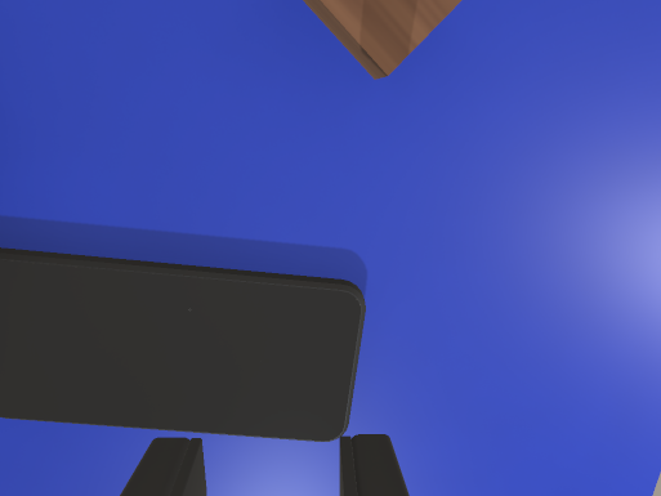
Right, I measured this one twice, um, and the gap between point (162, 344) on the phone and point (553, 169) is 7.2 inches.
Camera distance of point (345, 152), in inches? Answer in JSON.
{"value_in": 7.4}
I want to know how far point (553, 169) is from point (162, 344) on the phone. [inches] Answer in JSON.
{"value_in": 7.2}
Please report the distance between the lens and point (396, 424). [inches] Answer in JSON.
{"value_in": 9.1}
